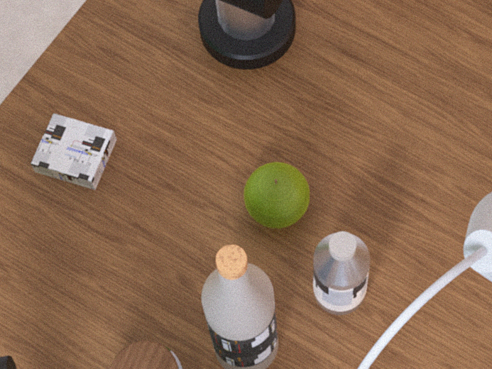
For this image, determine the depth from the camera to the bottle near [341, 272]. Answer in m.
approx. 1.36 m

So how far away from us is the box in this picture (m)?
approx. 1.53 m

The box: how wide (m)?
approx. 0.09 m

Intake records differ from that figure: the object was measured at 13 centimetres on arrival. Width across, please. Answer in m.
0.13 m

